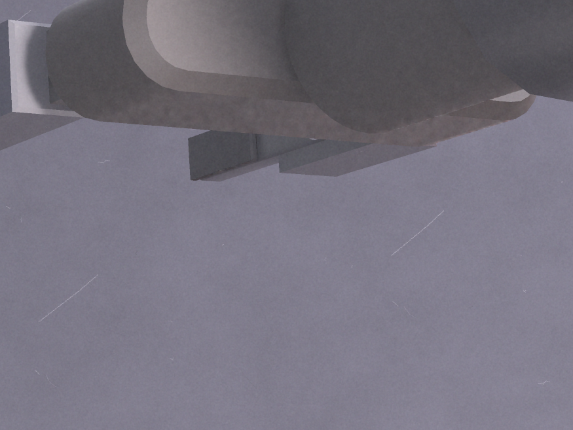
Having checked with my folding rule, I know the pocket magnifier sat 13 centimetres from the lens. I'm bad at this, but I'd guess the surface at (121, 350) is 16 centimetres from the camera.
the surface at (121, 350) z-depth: 159.4 centimetres
